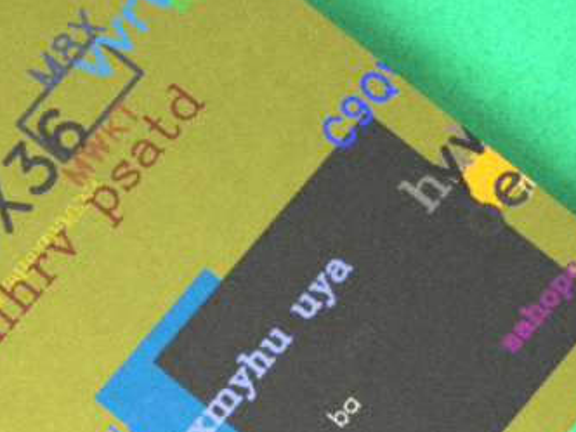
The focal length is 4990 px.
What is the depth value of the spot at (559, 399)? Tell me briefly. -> Approximately 114.5 cm.
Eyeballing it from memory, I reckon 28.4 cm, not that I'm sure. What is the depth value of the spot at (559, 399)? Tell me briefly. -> Around 114.5 cm.
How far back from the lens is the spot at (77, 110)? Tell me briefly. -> Maybe 116 cm.
